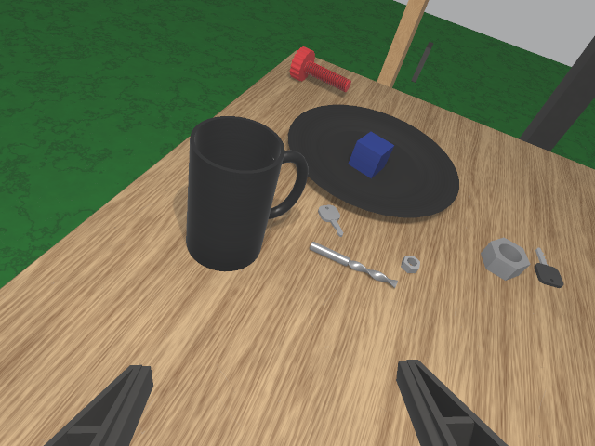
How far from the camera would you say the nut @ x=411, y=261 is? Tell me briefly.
The nut @ x=411, y=261 sits about 0.405 m away.
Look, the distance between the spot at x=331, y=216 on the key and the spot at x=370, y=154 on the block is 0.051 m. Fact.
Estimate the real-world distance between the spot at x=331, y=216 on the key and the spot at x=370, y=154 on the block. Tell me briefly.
0.051 m
